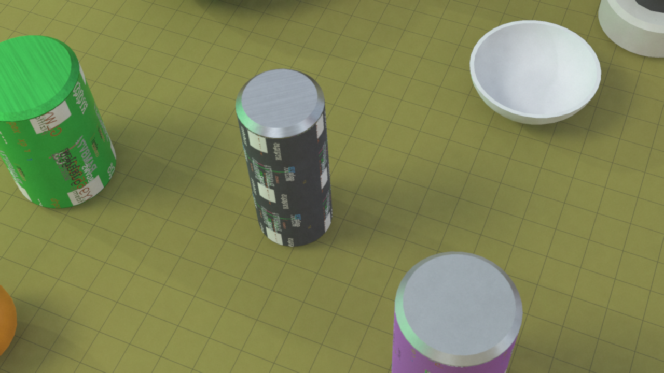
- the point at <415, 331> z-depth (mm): 454
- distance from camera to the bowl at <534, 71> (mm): 701
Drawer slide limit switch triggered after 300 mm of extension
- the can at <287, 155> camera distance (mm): 531
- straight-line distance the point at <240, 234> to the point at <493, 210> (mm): 180
